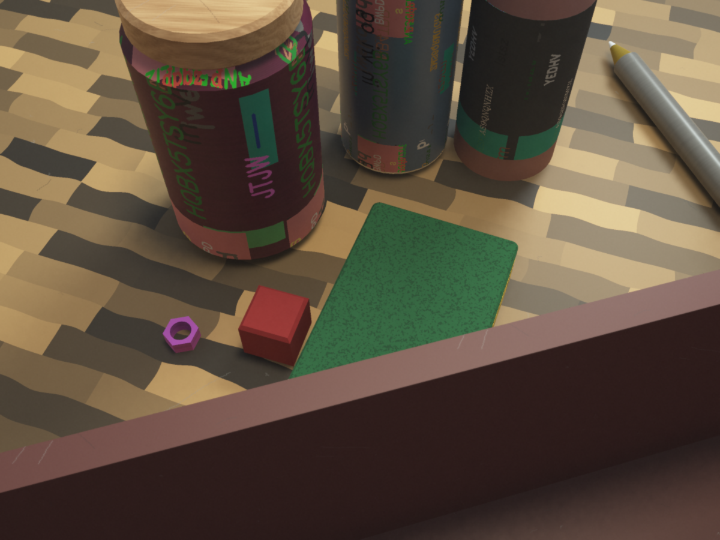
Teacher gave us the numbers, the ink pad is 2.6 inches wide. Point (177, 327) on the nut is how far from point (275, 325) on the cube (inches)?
1.9
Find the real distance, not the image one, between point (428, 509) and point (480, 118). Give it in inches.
6.9
